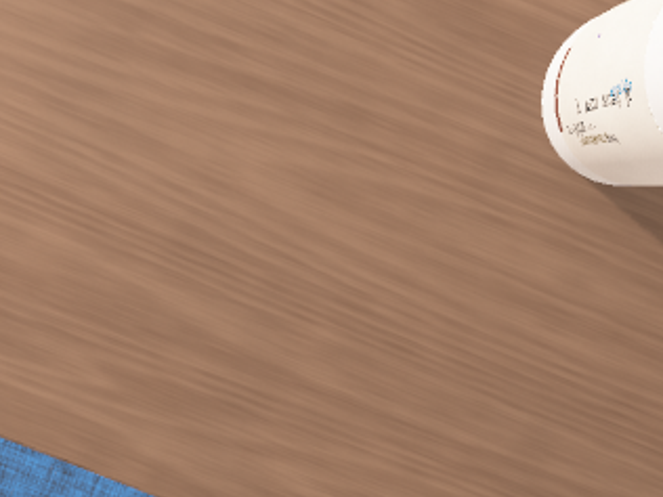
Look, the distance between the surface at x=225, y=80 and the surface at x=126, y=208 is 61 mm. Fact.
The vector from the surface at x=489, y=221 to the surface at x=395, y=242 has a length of 37 mm.
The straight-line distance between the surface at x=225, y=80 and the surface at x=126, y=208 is 61 mm.
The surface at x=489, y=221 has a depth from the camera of 343 mm.
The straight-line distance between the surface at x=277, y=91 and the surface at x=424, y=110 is 56 mm.
